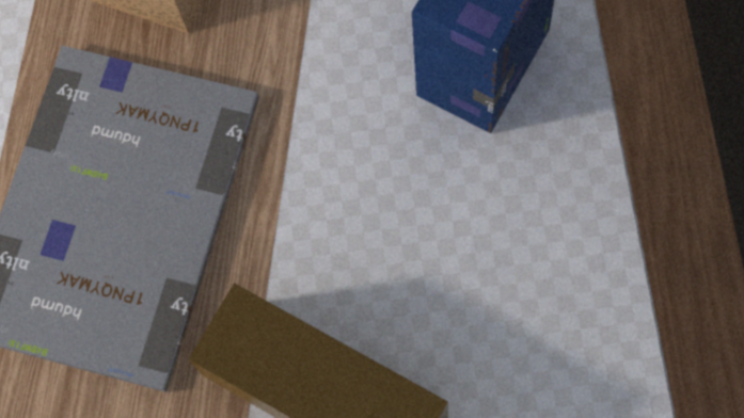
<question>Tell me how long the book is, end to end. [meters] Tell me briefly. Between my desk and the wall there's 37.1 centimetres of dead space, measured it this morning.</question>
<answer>0.231 meters, roughly.</answer>
